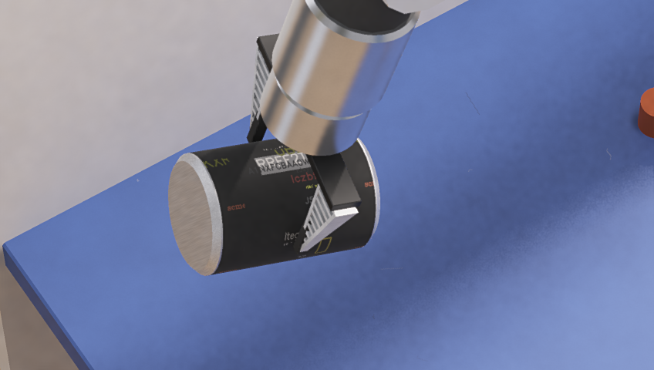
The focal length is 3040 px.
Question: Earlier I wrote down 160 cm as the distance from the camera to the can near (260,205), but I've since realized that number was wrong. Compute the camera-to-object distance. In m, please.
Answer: approx. 1.78 m

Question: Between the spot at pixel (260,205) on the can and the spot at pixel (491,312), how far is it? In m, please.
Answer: approx. 0.39 m

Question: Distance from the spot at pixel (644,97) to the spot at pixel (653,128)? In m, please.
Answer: approx. 0.02 m

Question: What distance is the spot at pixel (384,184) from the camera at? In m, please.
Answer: approx. 2.2 m

